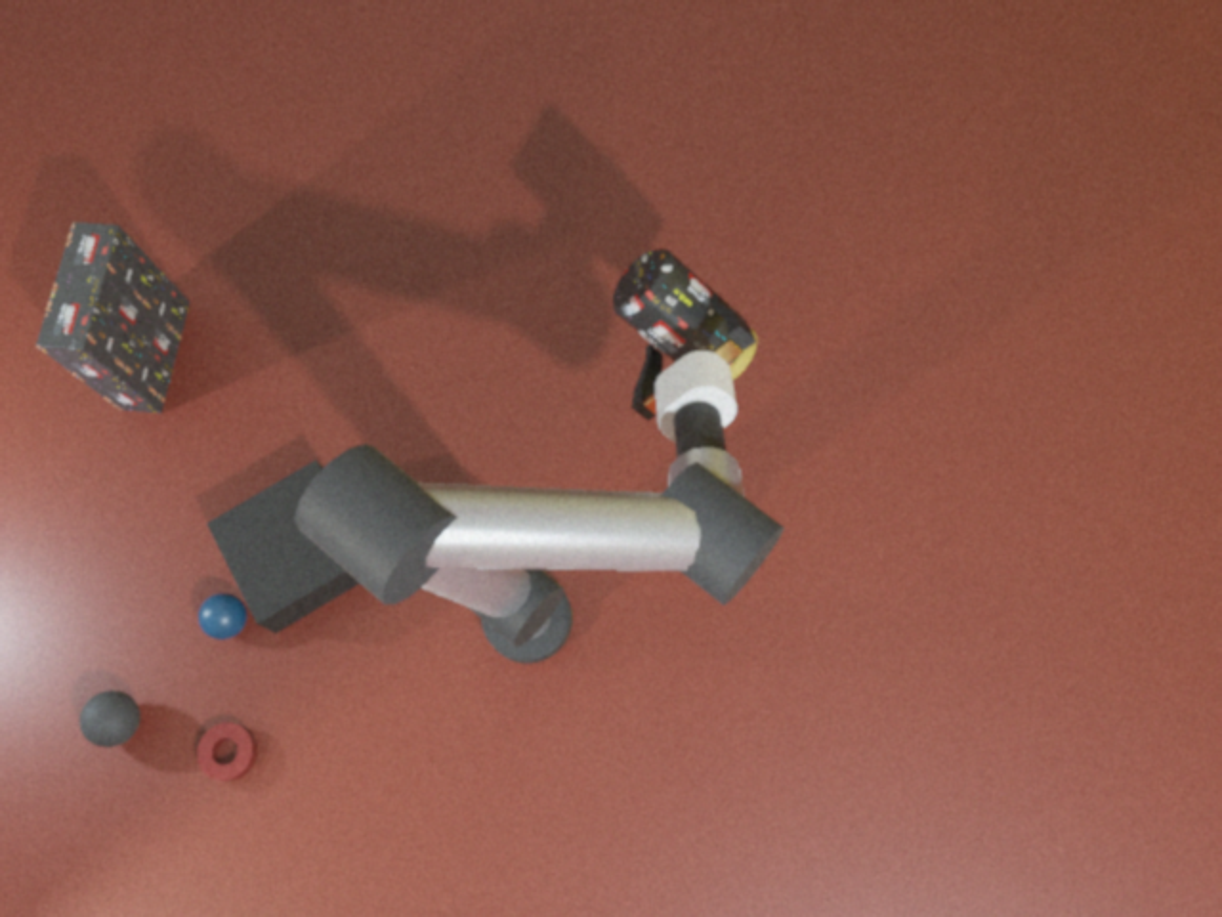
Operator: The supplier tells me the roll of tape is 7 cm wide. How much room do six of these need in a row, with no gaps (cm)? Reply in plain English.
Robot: That comes to 42 cm.
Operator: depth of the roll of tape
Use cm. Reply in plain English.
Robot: 132 cm from the camera.
